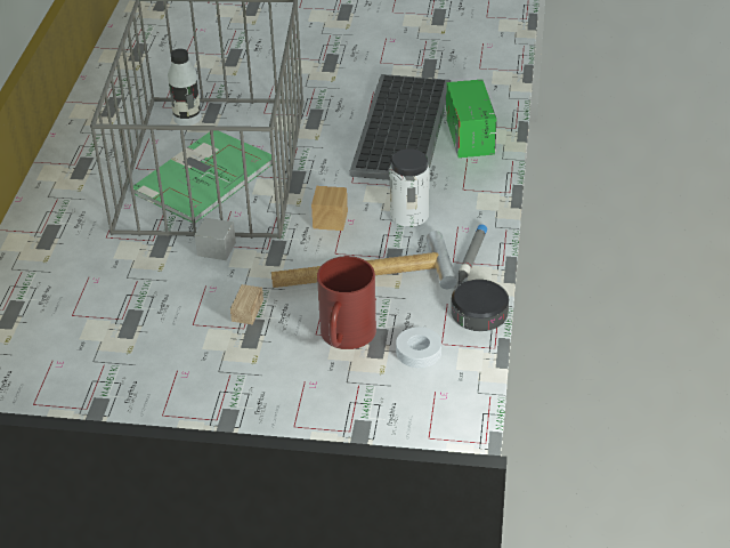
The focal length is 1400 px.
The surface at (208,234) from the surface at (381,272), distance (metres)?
0.28 m
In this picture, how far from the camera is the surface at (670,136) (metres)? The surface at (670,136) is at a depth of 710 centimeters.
7.1 m
